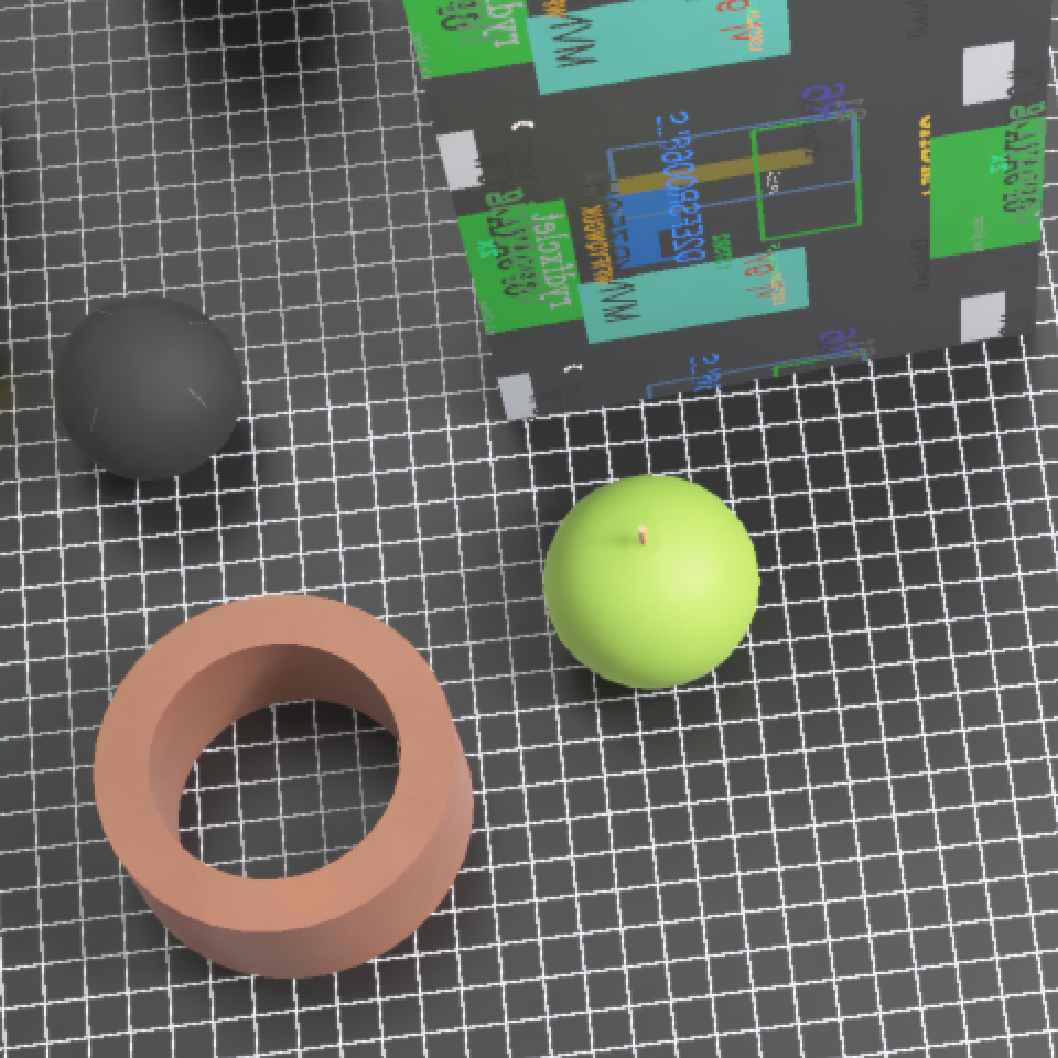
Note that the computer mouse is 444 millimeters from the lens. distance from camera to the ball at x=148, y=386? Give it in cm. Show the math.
Real size: about 5.7 cm
Edges: (54, 387), (241, 387)
Apparent size = 241 - 54 = 187 px
Focal length: about 3770 px
Depth = focal length * real size / apparent size = 3770 * 5.7 / 187 = 114.9 cm
